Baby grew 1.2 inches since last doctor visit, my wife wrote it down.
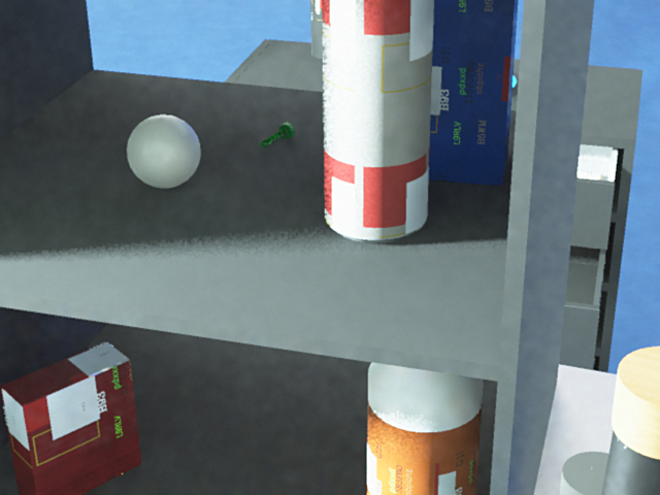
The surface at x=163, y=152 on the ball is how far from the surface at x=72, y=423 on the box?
7.1 inches

